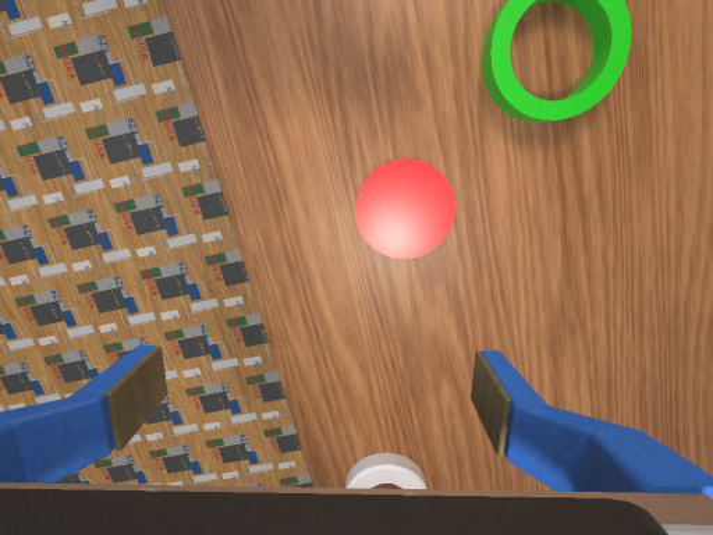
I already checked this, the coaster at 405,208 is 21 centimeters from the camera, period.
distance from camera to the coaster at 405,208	21 centimeters
